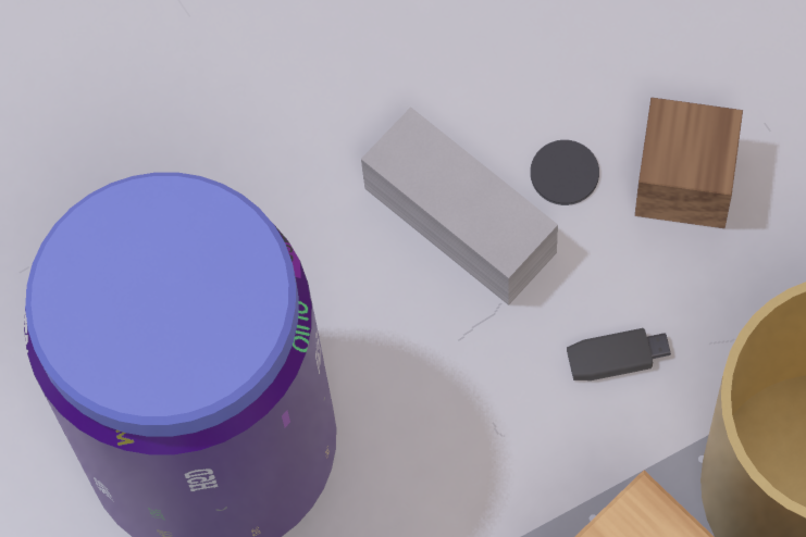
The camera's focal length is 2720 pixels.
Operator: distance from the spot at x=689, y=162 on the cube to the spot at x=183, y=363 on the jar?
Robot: 8.8 in
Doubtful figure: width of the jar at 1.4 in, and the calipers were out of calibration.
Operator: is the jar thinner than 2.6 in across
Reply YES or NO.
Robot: NO
